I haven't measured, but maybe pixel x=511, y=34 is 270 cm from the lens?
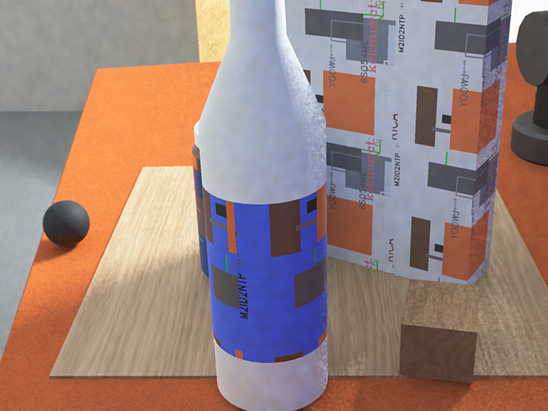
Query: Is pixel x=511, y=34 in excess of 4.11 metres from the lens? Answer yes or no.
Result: no
